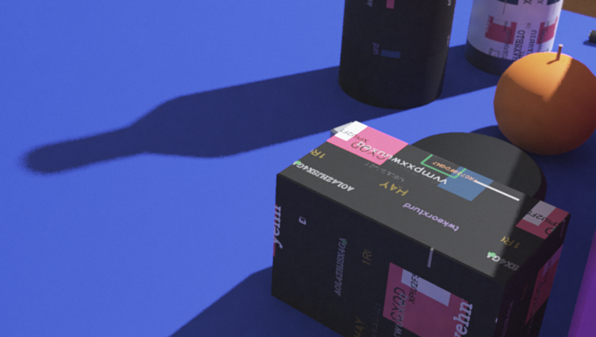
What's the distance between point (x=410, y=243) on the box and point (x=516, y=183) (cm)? approximately 13.5 cm
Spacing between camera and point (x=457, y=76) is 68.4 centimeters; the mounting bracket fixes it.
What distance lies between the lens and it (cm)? 68.4 cm
